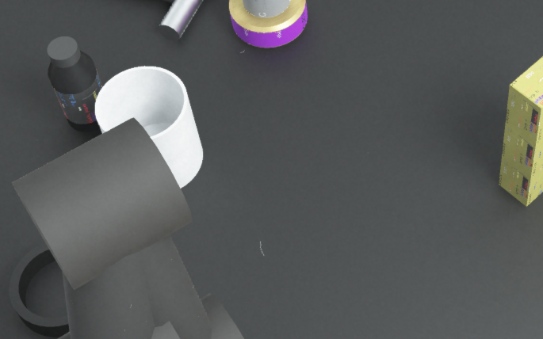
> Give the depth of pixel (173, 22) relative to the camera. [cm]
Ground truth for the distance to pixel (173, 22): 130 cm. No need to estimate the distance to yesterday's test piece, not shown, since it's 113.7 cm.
130 cm.
